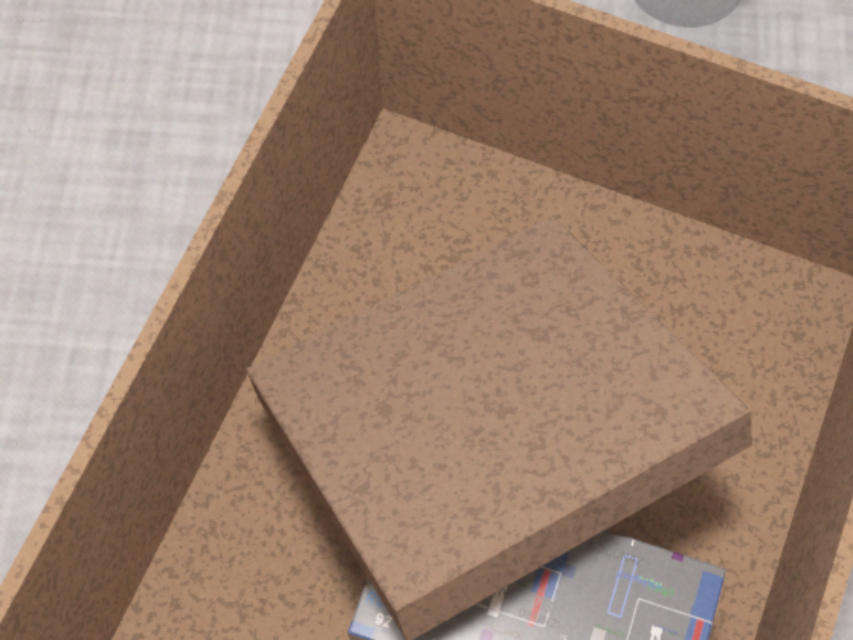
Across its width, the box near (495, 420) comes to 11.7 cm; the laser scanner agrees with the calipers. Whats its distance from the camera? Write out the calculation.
True size ≈ 11.7 cm (your figure)
Opposite edges: (325, 506), (655, 317)
Size in the image = sqrt((655 - 325)^2 + (506 - 317)^2) = 380 px
Focal length ≈ 1310 px
Distance from the camera = focal length * true size / size in the image = 1310 * 11.7 / 380 = 40.3 cm
